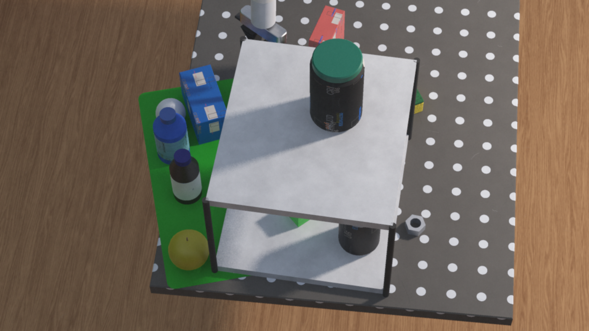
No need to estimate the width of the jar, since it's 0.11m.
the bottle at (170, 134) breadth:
0.08m.
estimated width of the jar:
0.11m.
